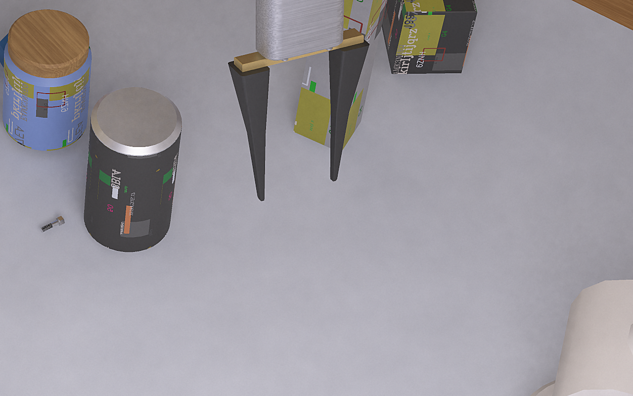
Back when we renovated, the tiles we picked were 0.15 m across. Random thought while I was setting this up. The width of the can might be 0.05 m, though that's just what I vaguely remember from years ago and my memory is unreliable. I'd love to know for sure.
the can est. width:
0.07 m.
